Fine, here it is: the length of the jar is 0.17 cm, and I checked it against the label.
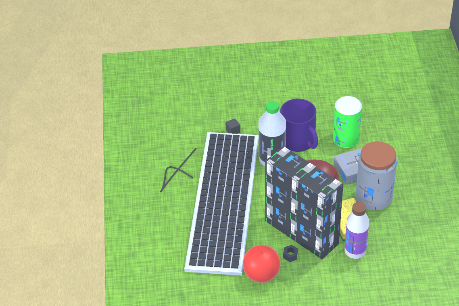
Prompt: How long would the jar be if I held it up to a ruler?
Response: Roughly 0.17 meters. The 0.17 cm figure must have the wrong number or unit.

